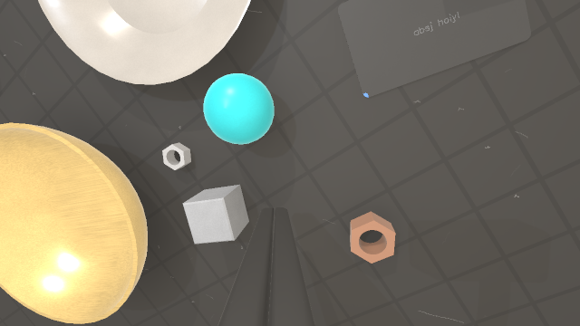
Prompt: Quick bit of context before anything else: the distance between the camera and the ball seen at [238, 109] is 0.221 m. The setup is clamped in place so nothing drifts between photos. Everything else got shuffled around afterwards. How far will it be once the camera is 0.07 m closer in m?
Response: 0.151 m.

